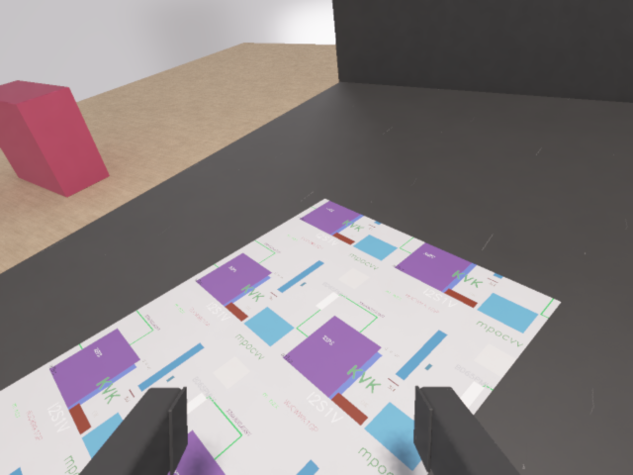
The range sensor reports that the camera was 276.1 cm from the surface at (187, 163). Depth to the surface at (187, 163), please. 276.1 cm
